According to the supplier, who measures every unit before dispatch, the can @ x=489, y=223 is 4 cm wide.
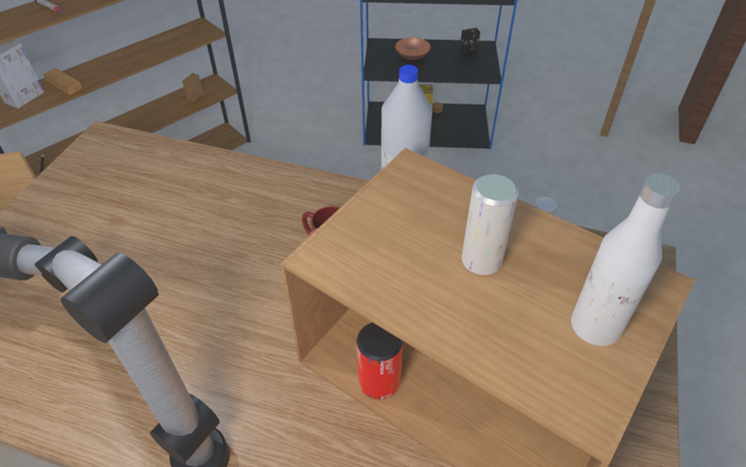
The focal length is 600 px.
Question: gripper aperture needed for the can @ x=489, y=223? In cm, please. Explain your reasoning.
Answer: Physical size = 4.0 cm, as given
So the width is 4.0 cm.
